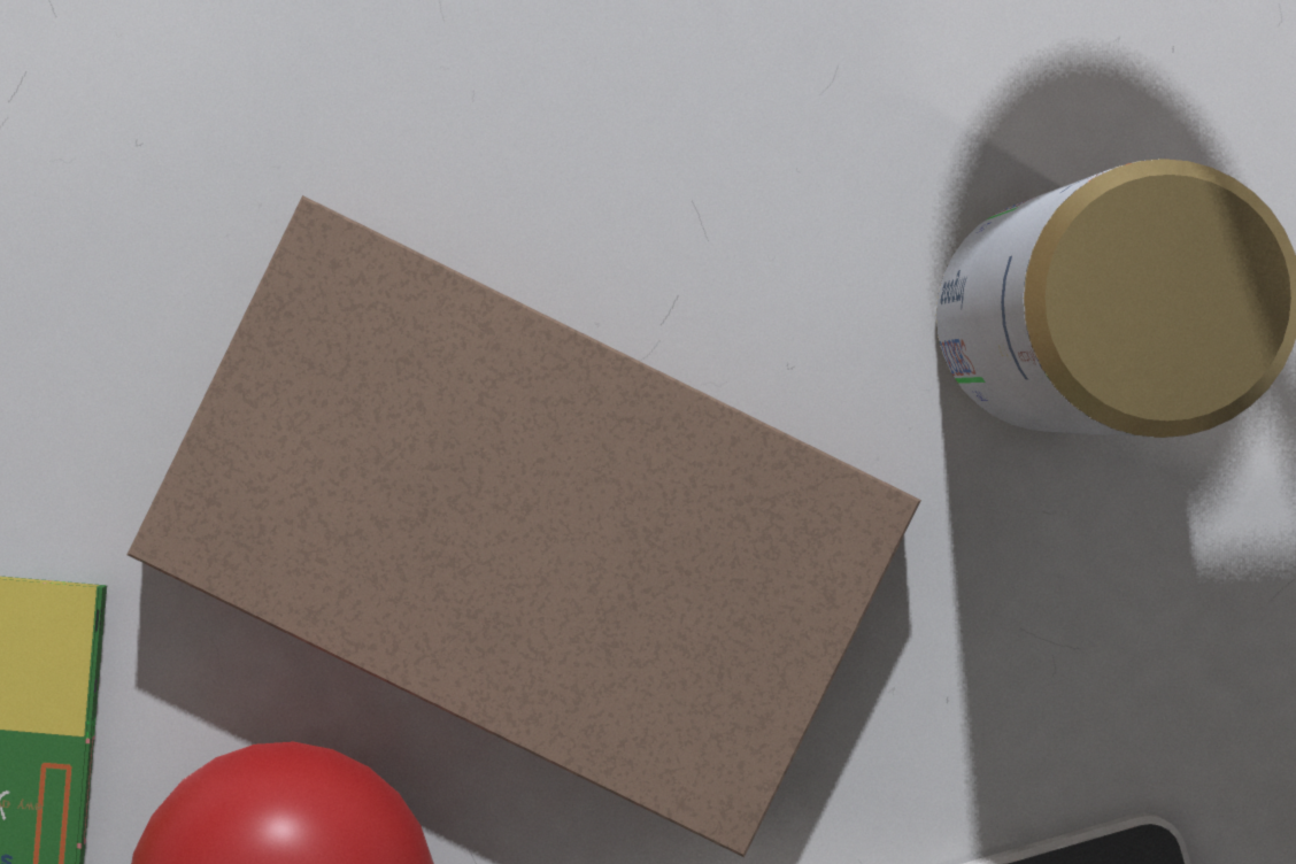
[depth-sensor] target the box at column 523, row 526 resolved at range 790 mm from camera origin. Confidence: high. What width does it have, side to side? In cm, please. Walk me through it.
Depth = 79.0 cm (as stated)
Endpoints: (435, 705), (612, 347)
Span in the image = √((612 - 435)² + (705 - 347)²) = 399 px
Focal length ≈ 2440 px
Actual span = depth · span in the image / focal length = 79.0 · 399 / 2440 = 12.9 cm
